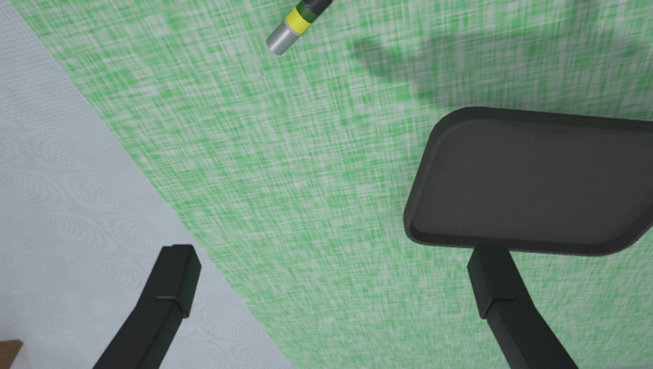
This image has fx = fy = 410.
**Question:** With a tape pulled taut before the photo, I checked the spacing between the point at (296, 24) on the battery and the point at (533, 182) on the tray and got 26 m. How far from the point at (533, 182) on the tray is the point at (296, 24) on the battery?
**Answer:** 26 m can't be right. It looks like about 25.5 cm.

